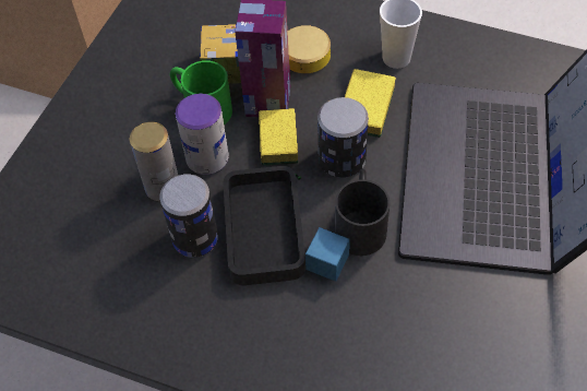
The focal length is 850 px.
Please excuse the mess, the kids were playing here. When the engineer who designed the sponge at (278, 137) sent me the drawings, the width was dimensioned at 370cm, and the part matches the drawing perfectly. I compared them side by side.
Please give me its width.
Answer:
That 370cm doesn't fit this picture. I'd estimate 5.5cm.
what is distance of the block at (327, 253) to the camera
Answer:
Depth: 117.1cm.
